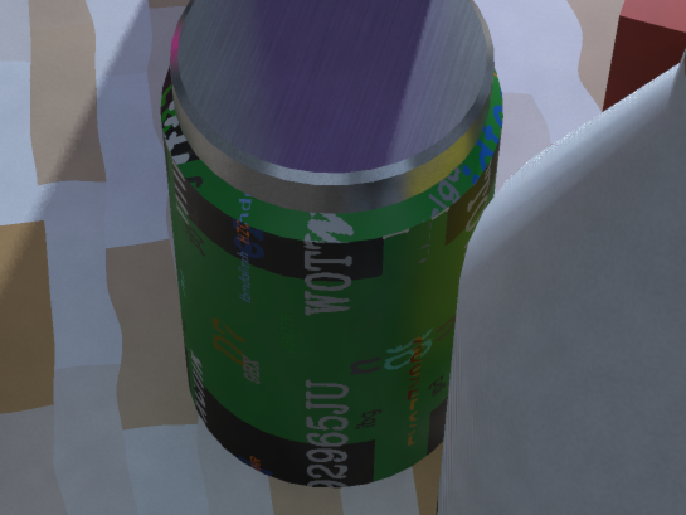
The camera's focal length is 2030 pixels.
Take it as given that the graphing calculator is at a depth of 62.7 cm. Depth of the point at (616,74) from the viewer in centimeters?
63.1
